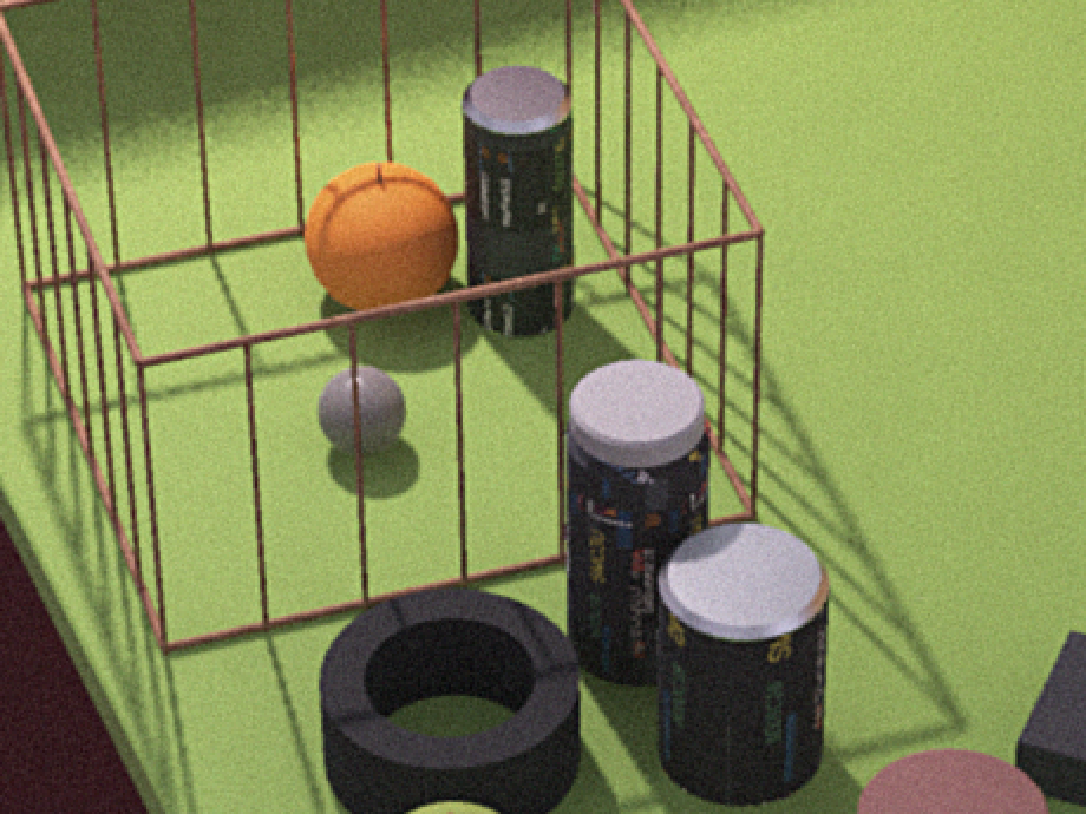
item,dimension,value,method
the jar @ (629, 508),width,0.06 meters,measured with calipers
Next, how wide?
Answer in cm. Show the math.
Actual size ≈ 6.0 cm (from the question)
Answer: 6.0 cm
